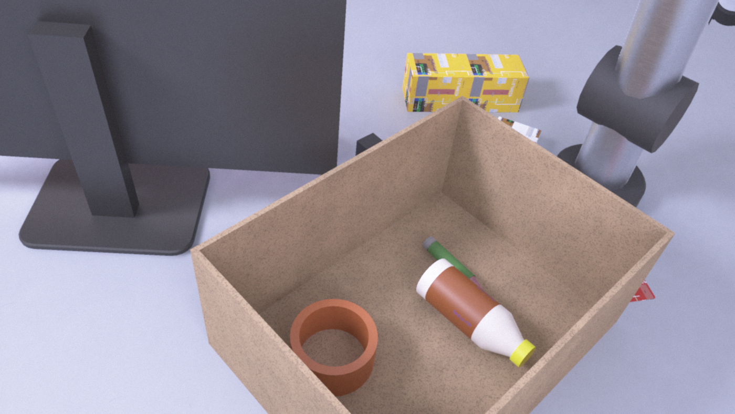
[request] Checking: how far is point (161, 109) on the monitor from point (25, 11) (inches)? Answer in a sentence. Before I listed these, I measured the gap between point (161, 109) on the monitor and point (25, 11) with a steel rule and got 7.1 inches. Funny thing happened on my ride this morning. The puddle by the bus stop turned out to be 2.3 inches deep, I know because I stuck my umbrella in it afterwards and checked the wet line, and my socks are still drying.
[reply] You said it's 7.1 inches.
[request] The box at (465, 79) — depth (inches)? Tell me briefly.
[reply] 43.2 inches.
